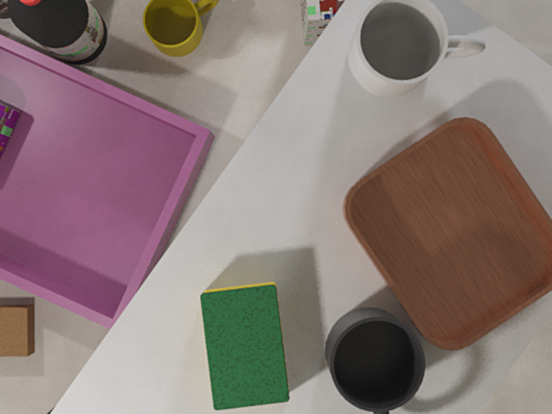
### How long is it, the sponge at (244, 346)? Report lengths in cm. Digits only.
10

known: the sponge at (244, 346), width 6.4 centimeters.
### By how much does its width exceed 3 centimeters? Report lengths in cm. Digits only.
3.4

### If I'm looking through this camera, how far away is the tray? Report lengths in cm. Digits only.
92

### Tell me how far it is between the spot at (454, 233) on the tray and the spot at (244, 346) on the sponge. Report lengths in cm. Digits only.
20.7

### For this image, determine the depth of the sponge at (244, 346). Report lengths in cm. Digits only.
88.4

